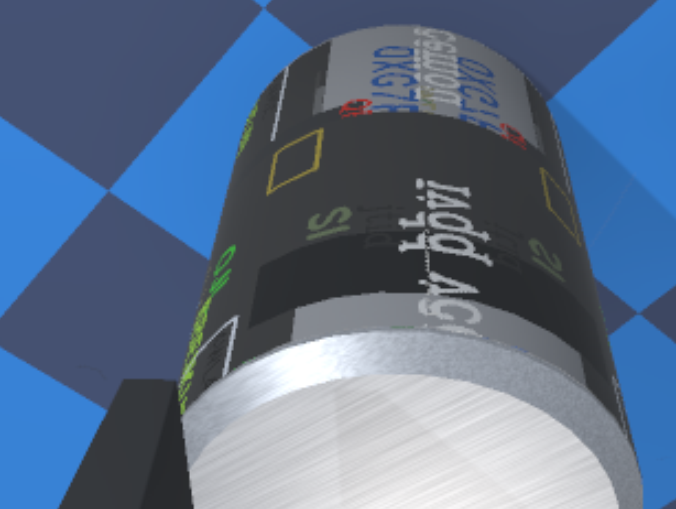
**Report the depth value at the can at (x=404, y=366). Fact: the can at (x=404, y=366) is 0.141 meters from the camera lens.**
0.141 meters

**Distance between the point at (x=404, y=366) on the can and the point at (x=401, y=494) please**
approx. 0.023 meters

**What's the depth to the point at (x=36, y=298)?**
approx. 0.277 meters

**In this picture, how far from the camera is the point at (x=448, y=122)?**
approx. 0.192 meters

